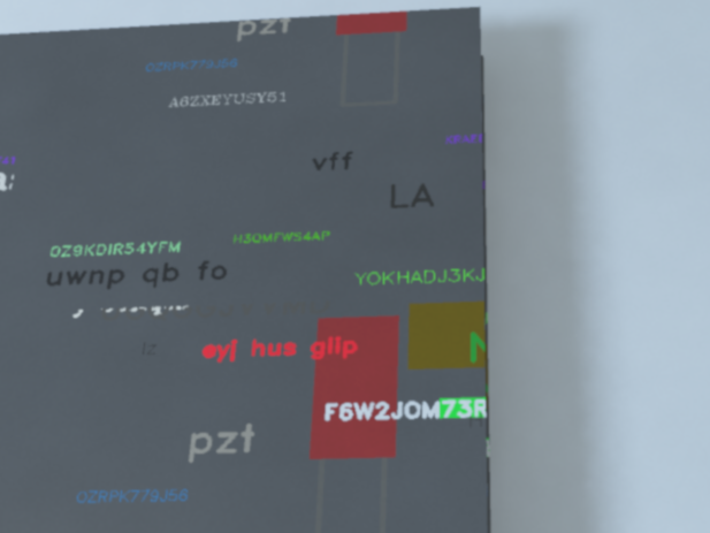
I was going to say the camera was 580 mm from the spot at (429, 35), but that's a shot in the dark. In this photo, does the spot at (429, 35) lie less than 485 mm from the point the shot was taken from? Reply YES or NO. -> YES
